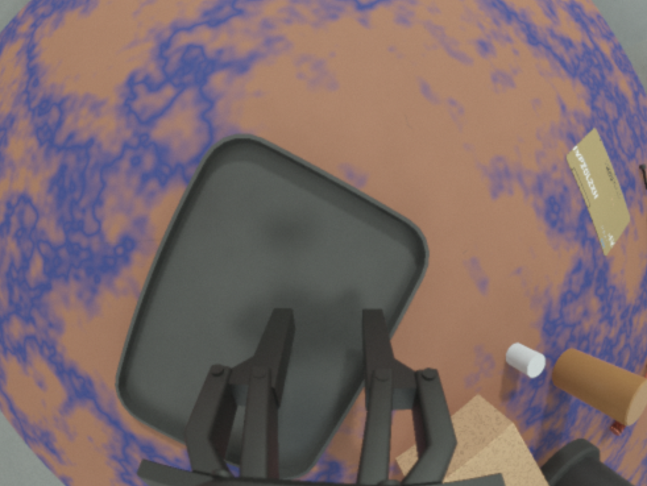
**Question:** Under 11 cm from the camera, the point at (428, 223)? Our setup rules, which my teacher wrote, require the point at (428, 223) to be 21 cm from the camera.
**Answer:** nope

